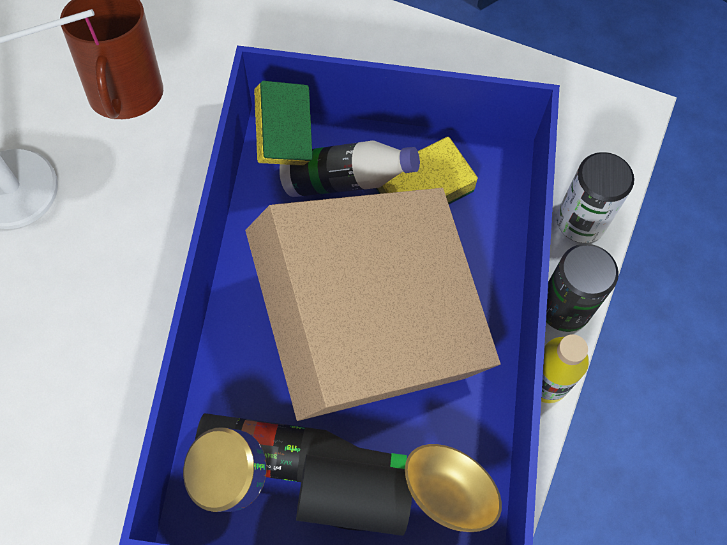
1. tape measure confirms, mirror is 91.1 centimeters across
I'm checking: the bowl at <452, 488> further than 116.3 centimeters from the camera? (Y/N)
N
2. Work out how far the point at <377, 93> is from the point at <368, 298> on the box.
~32.2 centimeters
